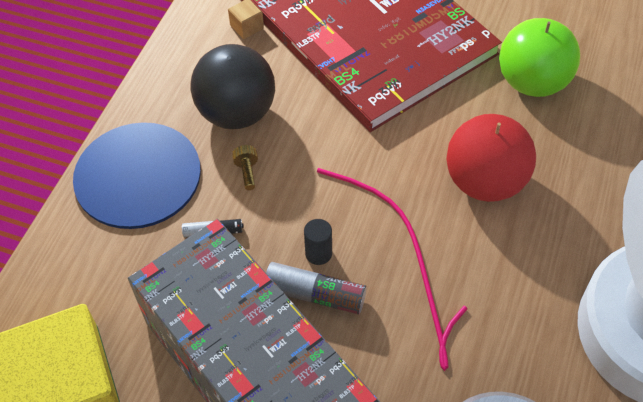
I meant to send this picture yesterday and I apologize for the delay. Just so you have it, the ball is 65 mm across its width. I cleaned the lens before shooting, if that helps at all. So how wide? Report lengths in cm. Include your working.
Physical size: about 6.5 cm (as stated)
There's nothing to calculate: the width is 6.5 cm.
